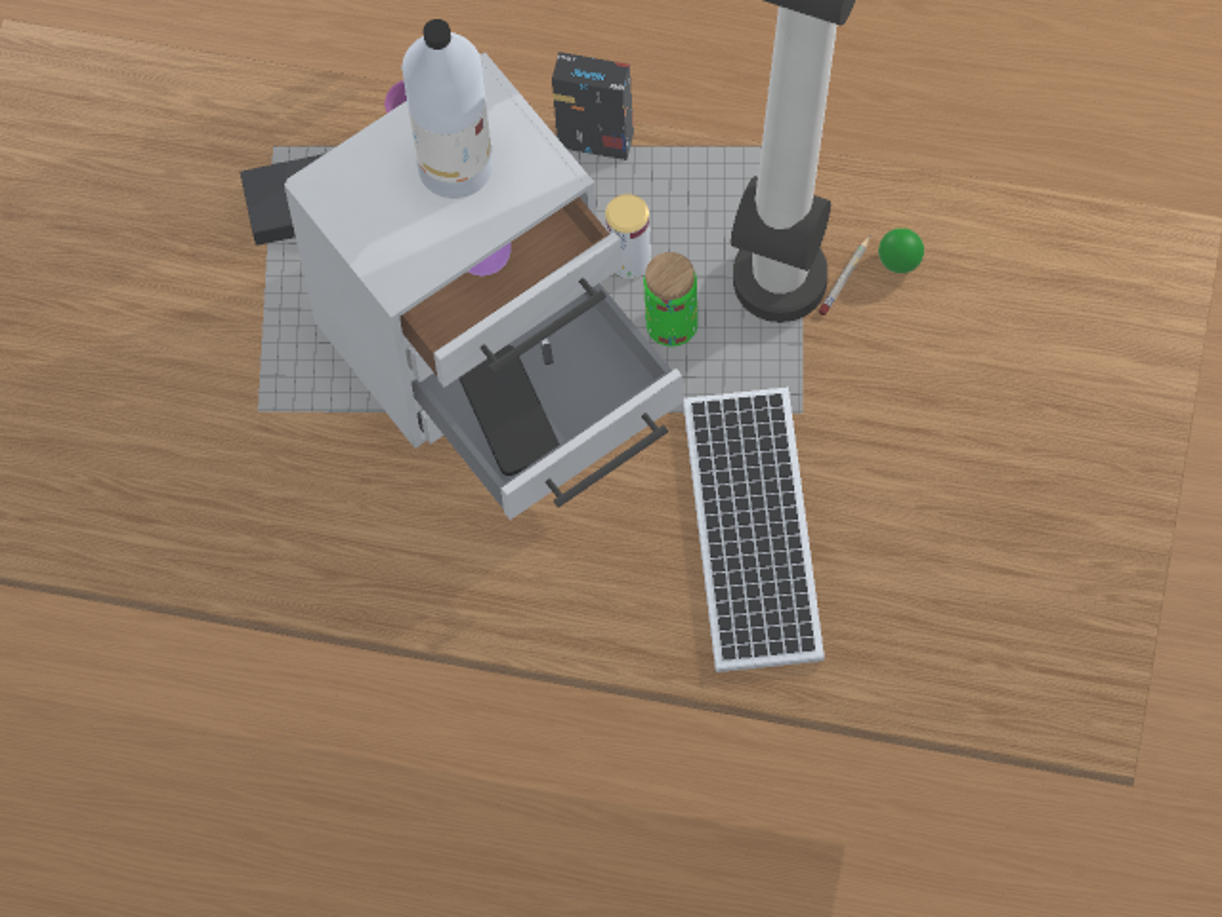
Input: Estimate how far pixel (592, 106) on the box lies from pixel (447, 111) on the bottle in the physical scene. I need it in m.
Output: 0.53 m
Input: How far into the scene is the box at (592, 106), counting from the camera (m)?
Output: 5.17 m
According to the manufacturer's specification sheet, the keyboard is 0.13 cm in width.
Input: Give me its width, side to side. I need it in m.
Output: Roughly 0.13 m. The 0.13 cm figure must have the wrong number or unit.
